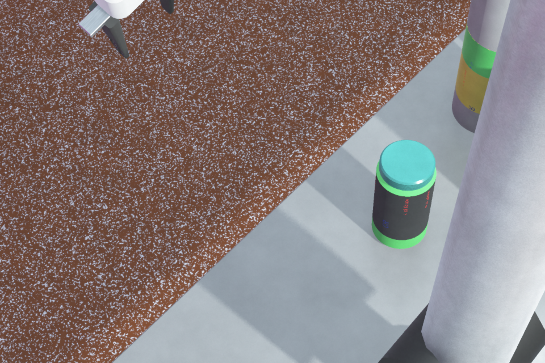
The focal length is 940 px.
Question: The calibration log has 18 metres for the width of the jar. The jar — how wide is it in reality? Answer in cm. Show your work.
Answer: 18 metres can't be right, so I'll go by the picture.
Depth ≈ 103.8 cm
Opposite edges: (375, 191), (432, 197)
Span in the image = √((432 − 375)² + (197 − 191)²) = 57 px
Physical span = depth × span in the image / focal length = 103.8 × 57 / 940 = 6.3 cm
